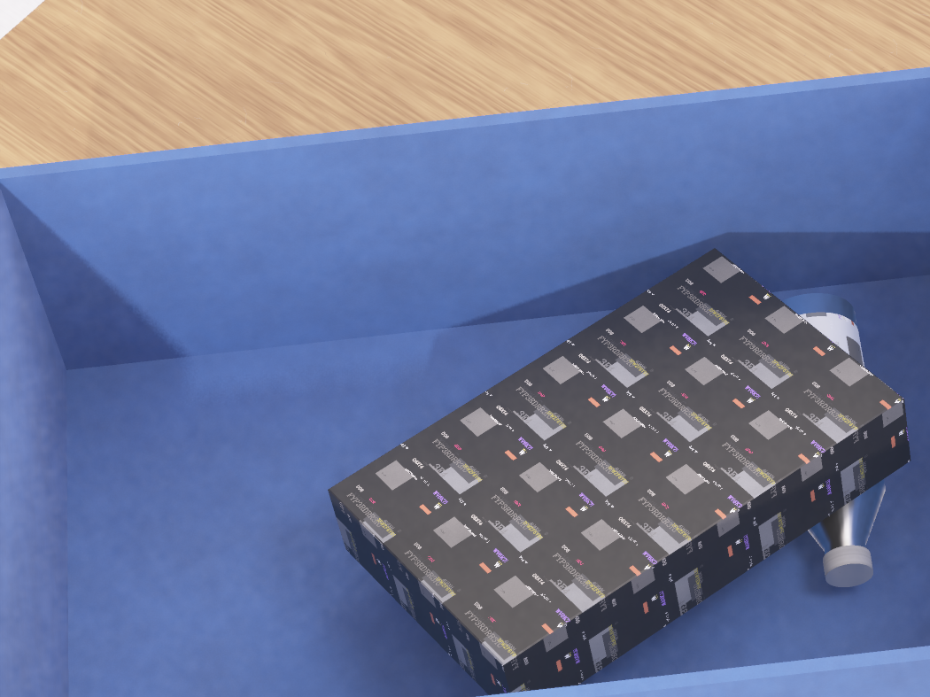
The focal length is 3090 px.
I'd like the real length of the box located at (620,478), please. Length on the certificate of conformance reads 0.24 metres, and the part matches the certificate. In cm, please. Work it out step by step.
Physical span = 24.0 cm (from the question)
Answer: 24.0 cm
